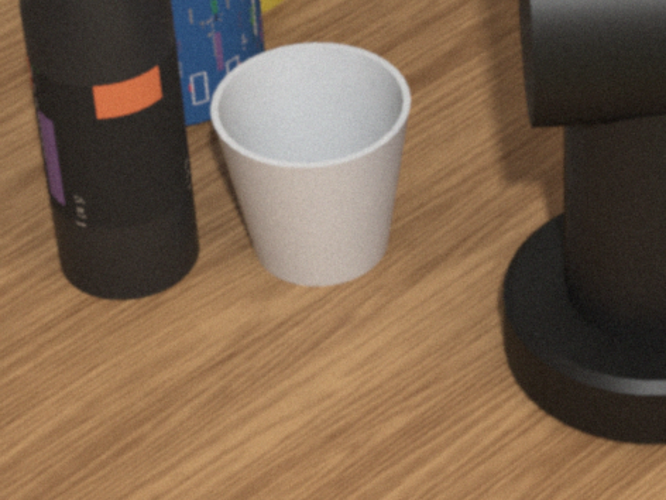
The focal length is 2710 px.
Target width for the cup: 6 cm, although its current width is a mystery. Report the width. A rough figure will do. Edge to edge, the cup spans 7 cm.
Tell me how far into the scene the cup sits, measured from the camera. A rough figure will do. The depth of the cup is 117 cm.
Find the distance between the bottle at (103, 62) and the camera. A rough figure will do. The depth of the bottle at (103, 62) is 106 cm.
